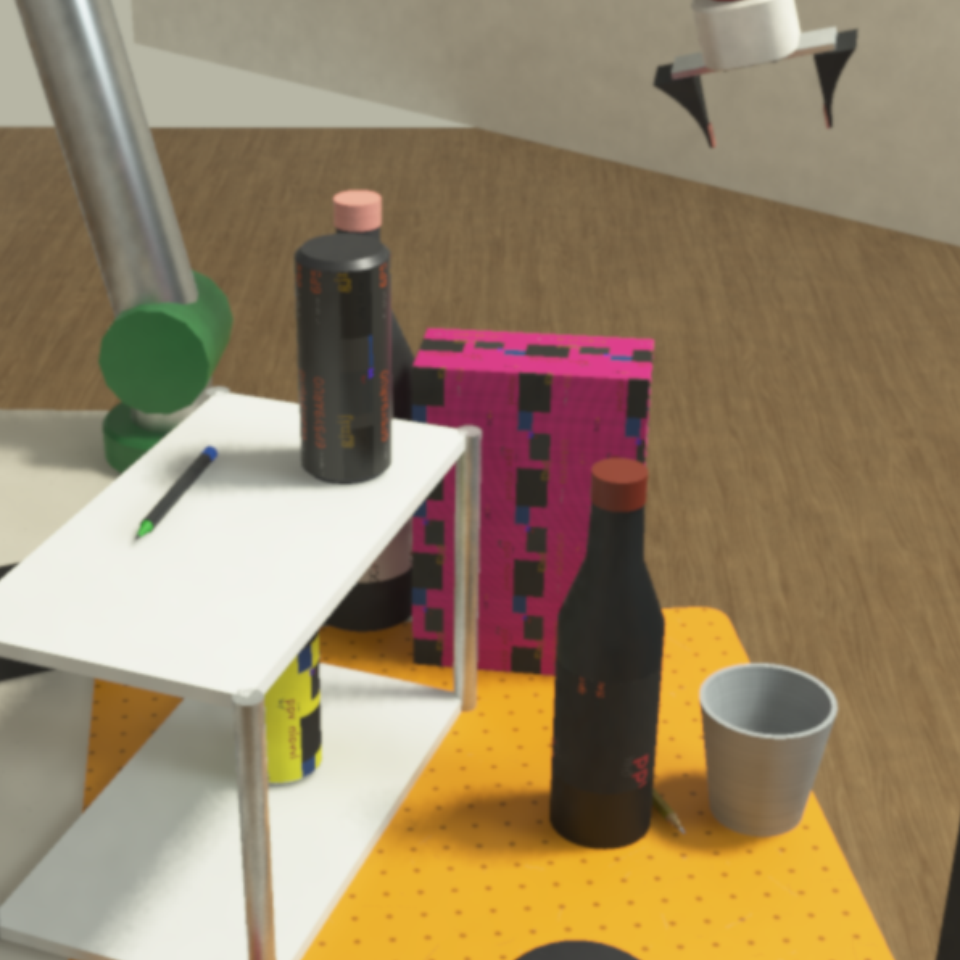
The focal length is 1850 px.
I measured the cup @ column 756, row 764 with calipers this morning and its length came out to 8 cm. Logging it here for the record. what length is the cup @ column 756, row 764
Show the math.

Physical span = 8.0 cm (from the question)
No estimate is needed, so the answer is 8.0 cm.
